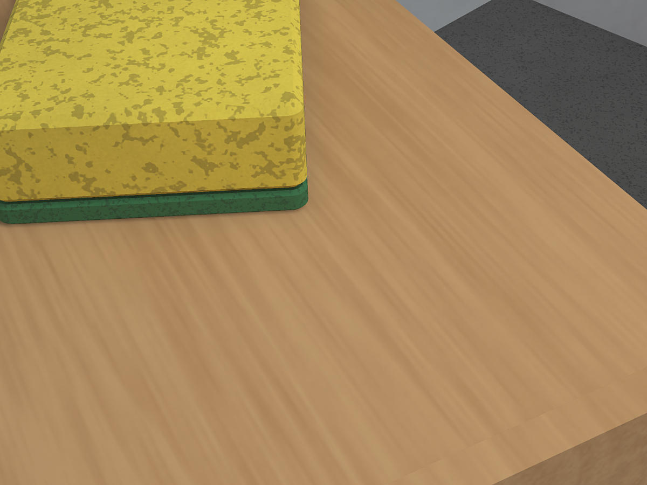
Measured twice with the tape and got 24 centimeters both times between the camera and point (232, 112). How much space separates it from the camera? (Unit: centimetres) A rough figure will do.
24
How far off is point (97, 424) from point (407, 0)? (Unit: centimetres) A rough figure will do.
260
